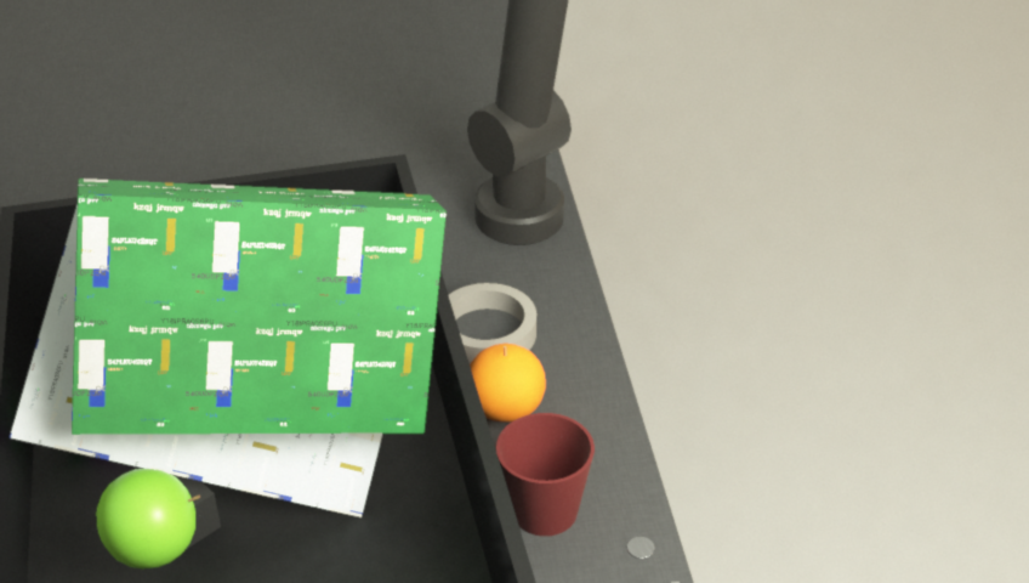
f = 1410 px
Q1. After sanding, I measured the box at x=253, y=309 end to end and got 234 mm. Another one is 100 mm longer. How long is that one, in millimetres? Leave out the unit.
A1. 334

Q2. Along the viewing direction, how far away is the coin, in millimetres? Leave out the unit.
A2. 1001

